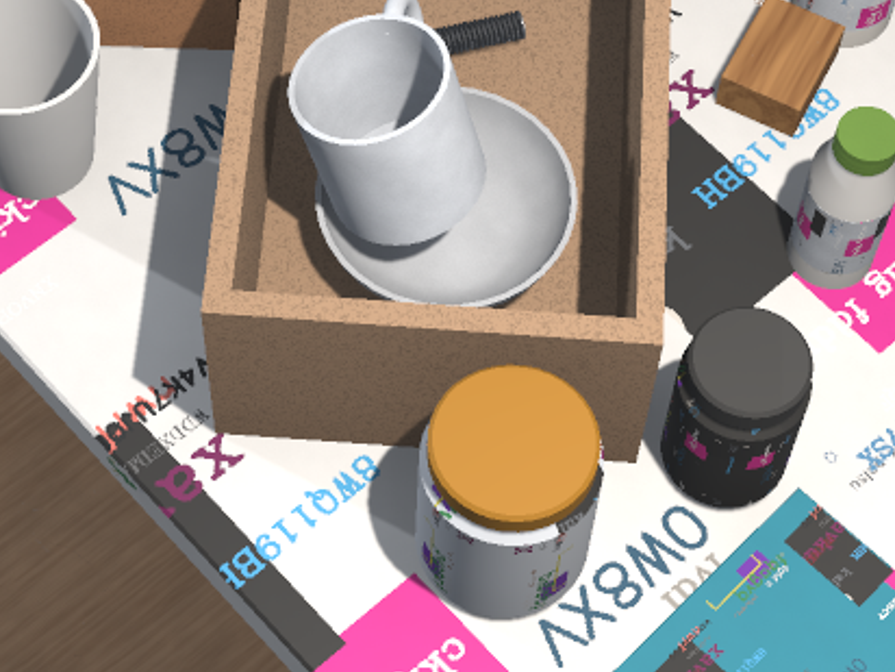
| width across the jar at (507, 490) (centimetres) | 7.7 |
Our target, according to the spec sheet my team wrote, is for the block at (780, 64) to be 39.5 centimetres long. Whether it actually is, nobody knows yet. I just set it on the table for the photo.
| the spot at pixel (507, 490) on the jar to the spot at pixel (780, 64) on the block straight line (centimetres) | 32.4 |
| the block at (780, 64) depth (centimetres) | 124.3 |
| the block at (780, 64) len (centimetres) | 6.3 |
